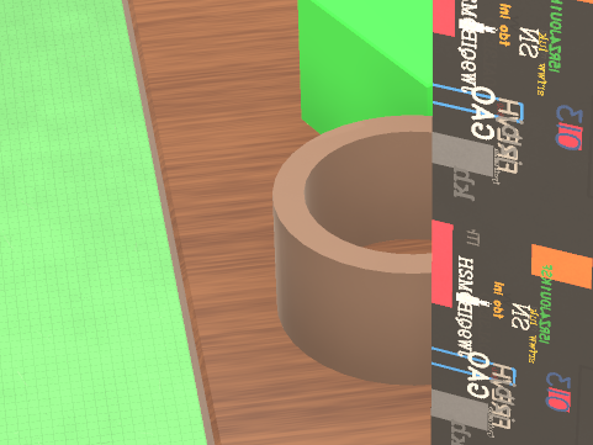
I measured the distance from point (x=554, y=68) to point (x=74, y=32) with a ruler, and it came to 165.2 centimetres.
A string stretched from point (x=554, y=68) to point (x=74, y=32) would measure 165.2 centimetres.
